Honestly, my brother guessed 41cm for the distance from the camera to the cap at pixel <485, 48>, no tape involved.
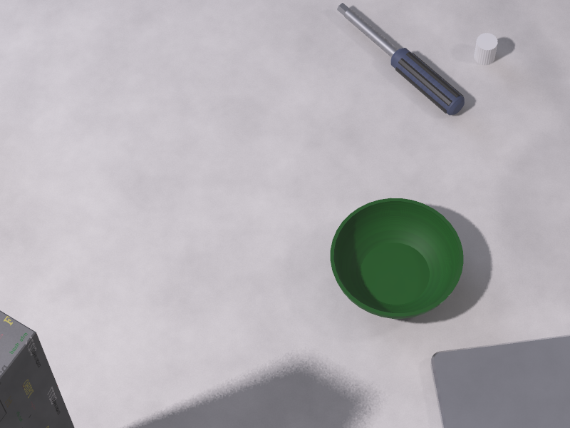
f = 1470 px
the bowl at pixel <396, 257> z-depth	124.5cm.
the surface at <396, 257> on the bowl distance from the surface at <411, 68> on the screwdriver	18.4cm.
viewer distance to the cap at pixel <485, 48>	132.3cm.
